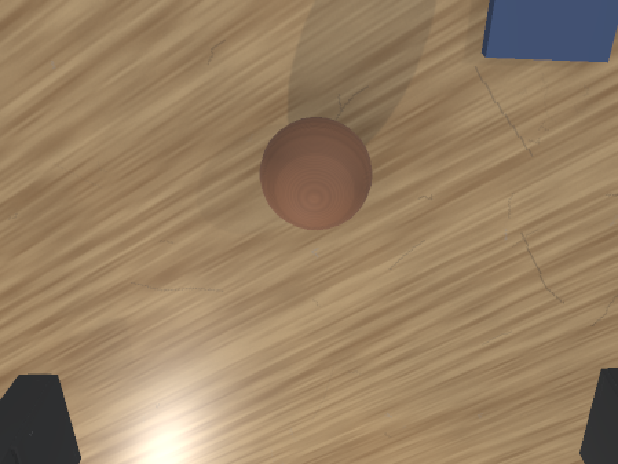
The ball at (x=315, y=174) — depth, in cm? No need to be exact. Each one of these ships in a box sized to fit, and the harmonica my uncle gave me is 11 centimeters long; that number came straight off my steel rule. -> 21
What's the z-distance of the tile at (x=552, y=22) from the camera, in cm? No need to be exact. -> 21
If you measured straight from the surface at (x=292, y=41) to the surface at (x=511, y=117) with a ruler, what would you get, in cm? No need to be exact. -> 9
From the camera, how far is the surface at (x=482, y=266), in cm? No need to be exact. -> 27
